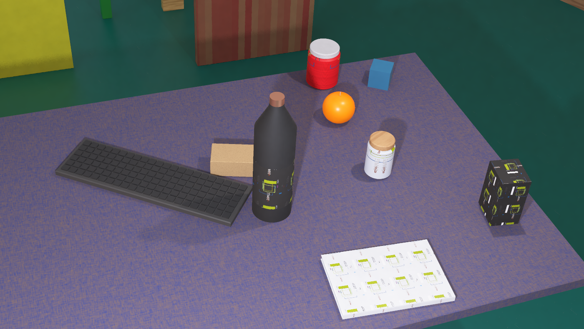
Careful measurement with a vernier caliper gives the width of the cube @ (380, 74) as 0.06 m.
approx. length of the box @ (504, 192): 0.16 m
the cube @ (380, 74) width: 0.06 m
